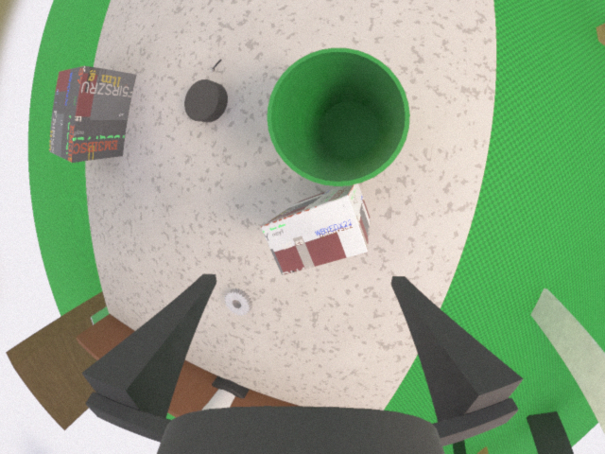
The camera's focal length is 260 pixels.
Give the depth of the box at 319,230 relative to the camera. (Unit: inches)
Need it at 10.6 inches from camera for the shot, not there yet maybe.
6.6 inches

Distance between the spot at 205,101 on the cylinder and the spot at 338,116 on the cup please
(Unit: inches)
5.7 inches

